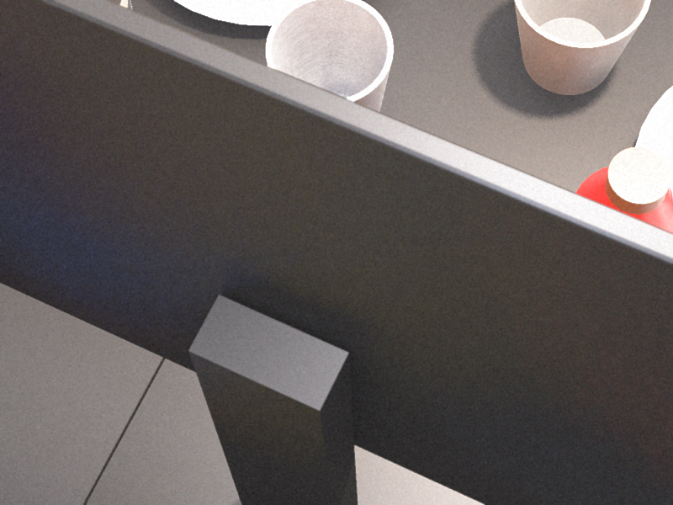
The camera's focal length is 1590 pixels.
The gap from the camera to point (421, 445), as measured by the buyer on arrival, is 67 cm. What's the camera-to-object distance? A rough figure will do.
The depth is 67 cm.
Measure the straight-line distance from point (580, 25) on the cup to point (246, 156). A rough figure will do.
I get 53 cm.
